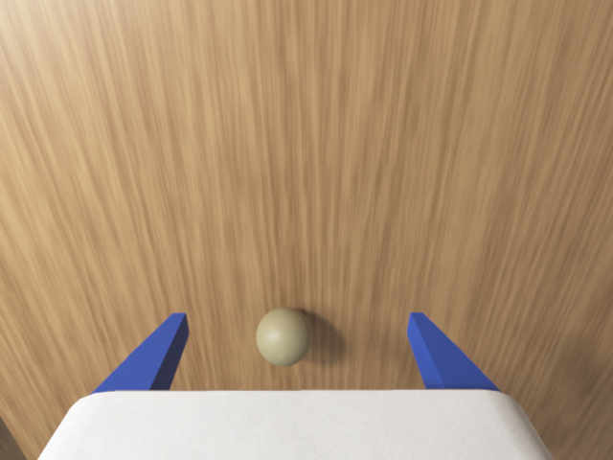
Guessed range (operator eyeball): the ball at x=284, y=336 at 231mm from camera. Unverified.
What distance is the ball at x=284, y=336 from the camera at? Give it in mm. about 272mm
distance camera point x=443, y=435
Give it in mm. about 93mm
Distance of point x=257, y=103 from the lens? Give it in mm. about 233mm
